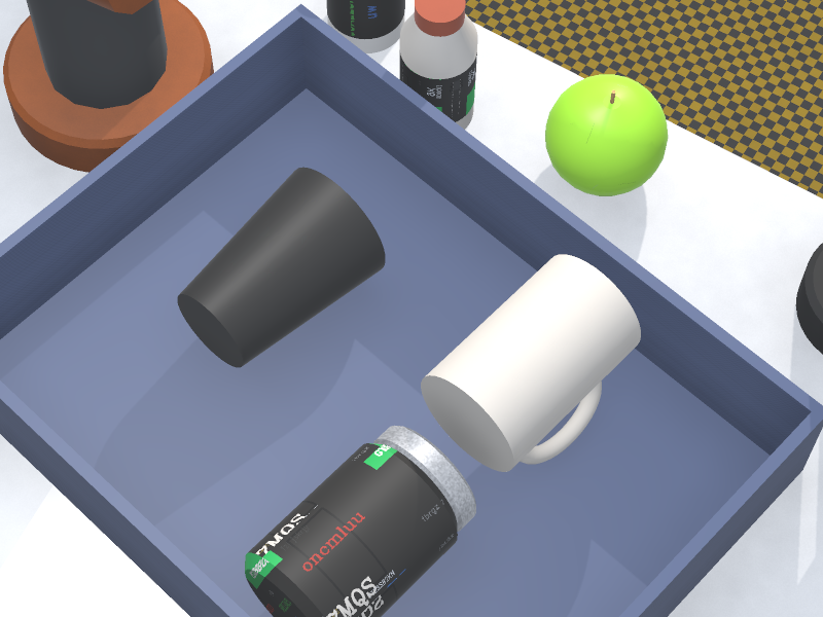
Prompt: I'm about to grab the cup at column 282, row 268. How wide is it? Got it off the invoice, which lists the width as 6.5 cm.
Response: 6.5 cm wide.

